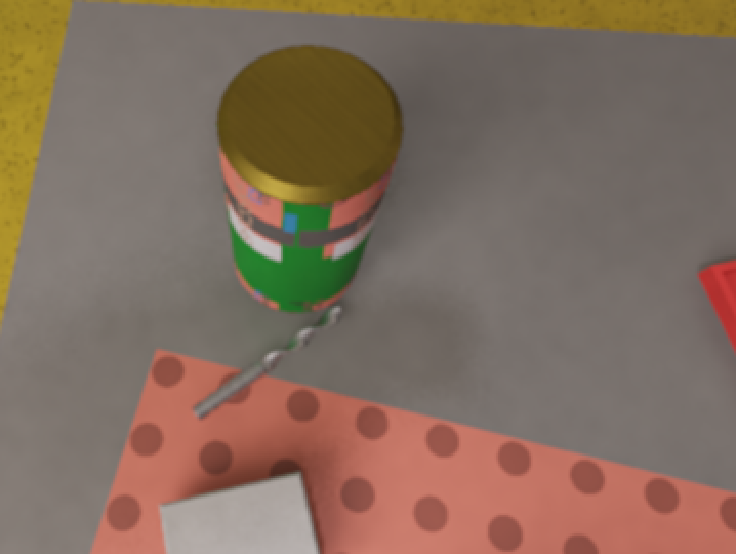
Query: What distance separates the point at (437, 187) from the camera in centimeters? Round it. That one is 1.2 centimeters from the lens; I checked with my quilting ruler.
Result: 1.2 centimeters can't be right. It looks like about 36 centimeters.
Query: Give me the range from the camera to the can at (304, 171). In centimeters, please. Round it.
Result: About 21 centimeters
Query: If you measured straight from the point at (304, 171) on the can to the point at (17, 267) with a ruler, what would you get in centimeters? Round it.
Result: About 19 centimeters
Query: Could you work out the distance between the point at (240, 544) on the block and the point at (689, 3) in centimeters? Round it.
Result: About 161 centimeters
